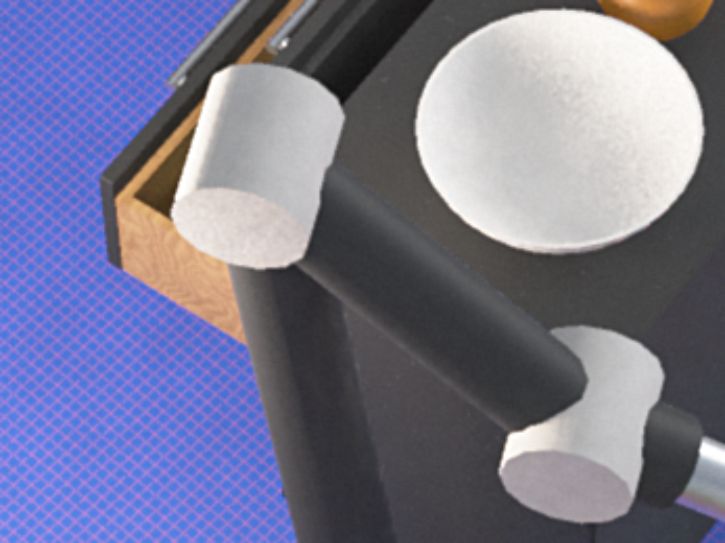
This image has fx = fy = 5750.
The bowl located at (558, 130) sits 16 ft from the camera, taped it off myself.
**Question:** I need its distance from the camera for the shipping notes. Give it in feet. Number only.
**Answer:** 16

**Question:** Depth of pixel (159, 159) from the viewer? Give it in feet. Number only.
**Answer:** 16.8

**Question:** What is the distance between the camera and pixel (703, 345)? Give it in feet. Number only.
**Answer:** 16.2

